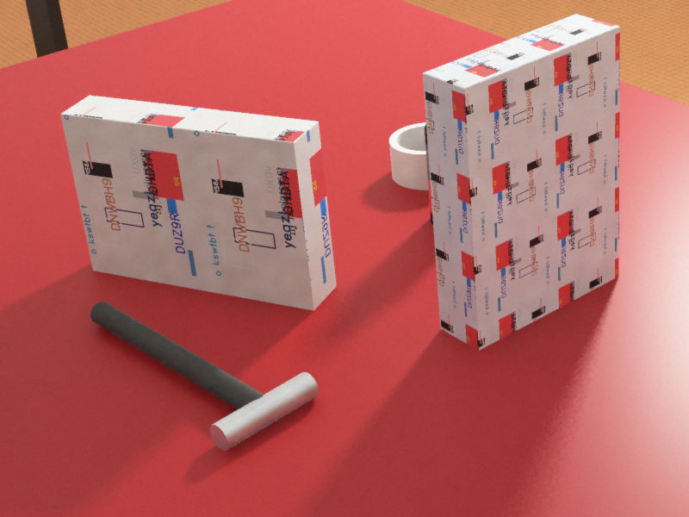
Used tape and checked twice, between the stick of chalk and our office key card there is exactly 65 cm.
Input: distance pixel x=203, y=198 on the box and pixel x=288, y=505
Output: Around 39.9 cm.
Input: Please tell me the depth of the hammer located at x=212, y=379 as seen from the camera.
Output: Around 132.6 cm.
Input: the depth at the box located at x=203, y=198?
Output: Around 145.7 cm.
